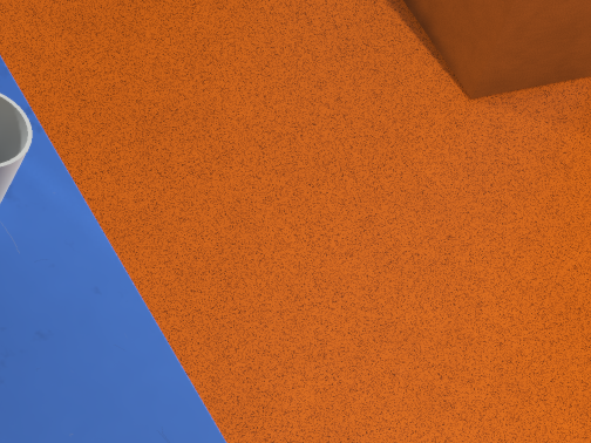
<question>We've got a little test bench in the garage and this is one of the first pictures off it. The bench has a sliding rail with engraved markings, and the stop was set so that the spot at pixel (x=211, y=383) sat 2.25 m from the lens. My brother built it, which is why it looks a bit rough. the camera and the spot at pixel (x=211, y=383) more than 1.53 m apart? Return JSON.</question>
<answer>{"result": true}</answer>
